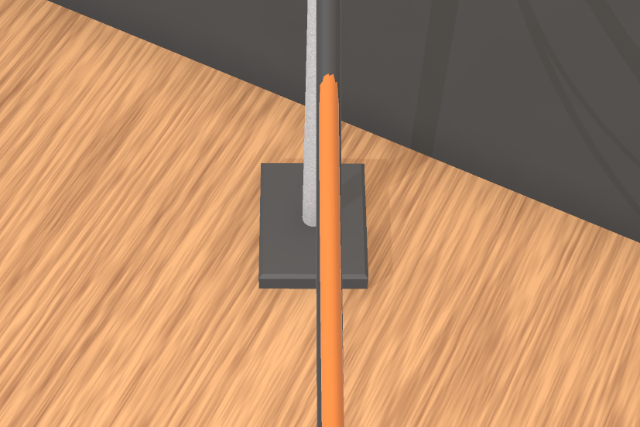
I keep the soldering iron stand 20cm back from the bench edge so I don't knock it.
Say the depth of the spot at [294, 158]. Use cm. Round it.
74
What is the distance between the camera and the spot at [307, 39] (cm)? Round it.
56
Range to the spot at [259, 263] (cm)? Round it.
68
